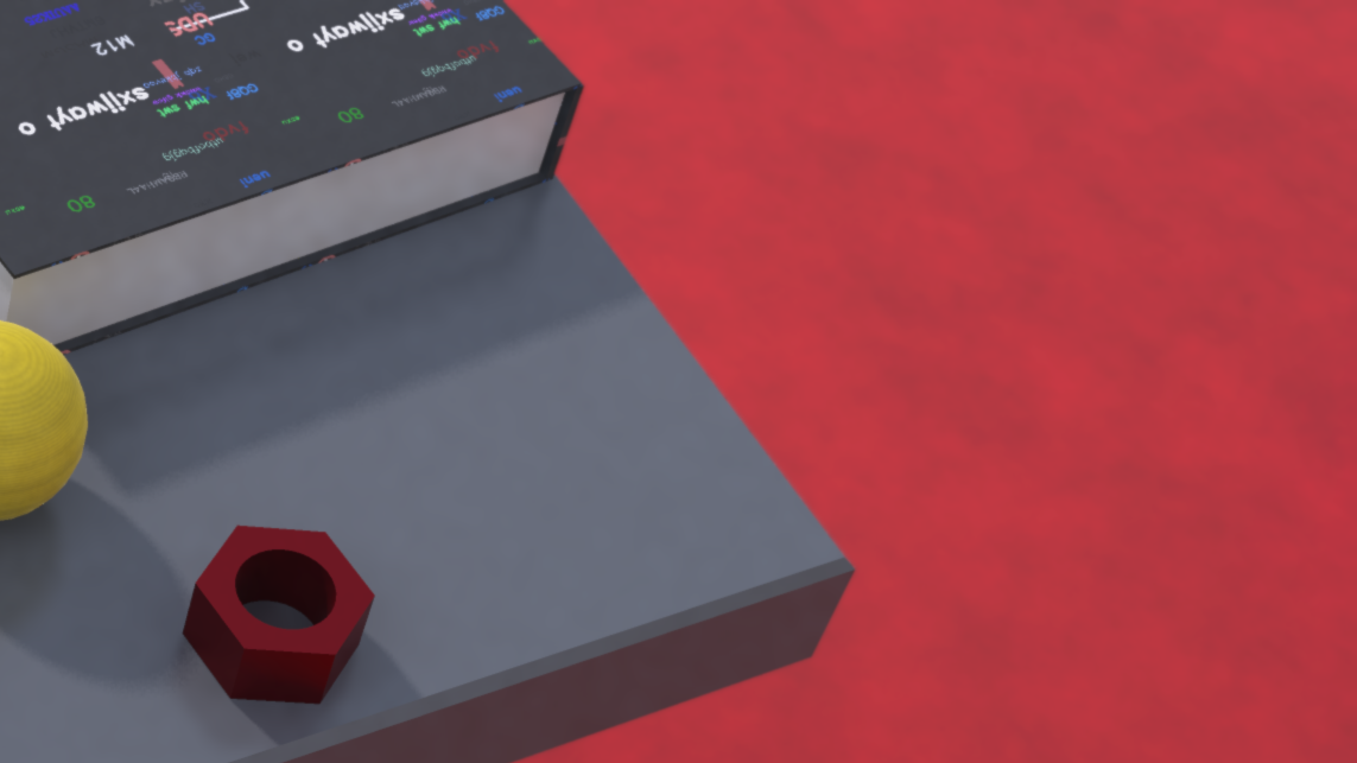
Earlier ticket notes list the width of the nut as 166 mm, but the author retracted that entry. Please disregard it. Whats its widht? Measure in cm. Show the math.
Distance from the camera ≈ 50.0 cm
Endpoints: (206, 568), (347, 660)
Span in pixels = √((347 - 206)² + (660 - 568)²) = 168 px
Focal length ≈ 3100 px
True span = distance from the camera × span in pixels / focal length = 50.0 × 168 / 3100 = 2.7 cm
